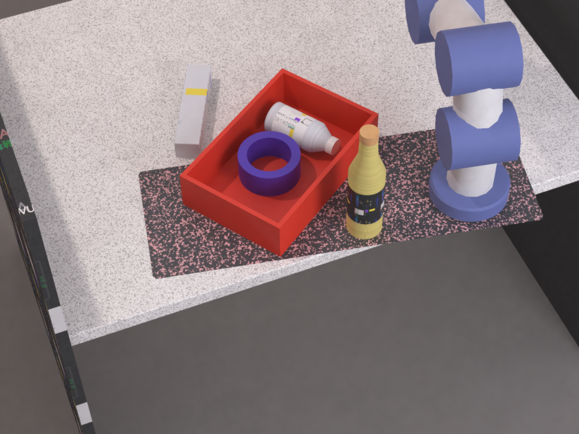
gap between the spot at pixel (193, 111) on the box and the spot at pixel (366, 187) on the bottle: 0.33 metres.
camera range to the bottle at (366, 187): 1.61 metres
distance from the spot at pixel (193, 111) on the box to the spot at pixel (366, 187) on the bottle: 0.33 metres
